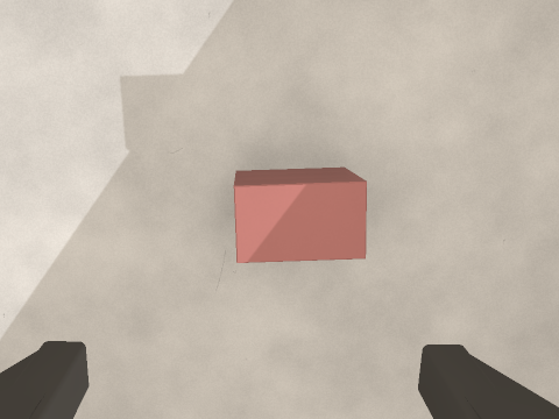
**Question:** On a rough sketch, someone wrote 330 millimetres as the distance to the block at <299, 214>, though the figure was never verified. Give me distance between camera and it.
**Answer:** 196 millimetres

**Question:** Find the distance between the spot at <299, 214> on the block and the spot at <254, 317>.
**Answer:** 79 millimetres

